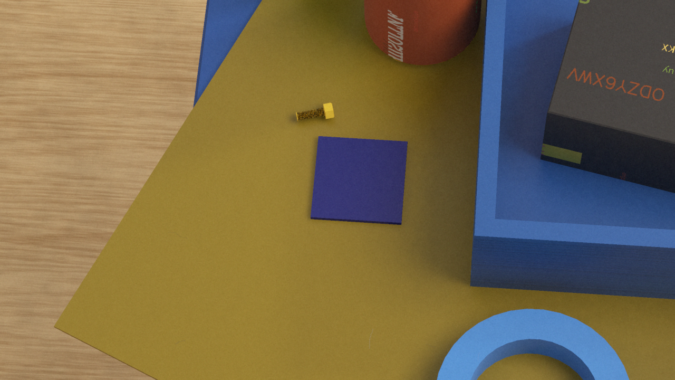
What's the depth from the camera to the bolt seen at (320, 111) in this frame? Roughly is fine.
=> roughly 1.21 m
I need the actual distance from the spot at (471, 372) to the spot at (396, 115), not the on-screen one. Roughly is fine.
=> roughly 0.19 m
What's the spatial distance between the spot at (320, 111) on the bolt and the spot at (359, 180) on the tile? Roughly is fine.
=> roughly 0.05 m
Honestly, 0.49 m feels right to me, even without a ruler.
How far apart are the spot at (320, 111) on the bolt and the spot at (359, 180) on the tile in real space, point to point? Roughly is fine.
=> roughly 0.05 m
